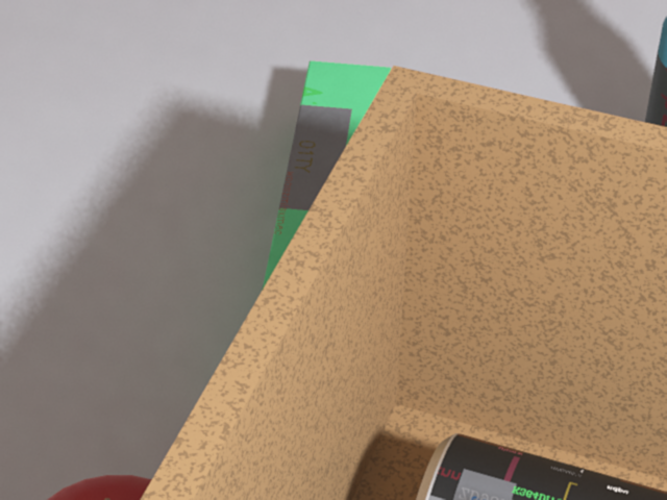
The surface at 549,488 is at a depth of 24.1 in.
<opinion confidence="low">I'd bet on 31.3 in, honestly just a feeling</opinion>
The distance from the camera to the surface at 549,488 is 24.1 in.
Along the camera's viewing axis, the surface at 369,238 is 23.8 in out.
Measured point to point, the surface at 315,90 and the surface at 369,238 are 9.9 in apart.
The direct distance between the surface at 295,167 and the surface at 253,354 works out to 11.4 in.
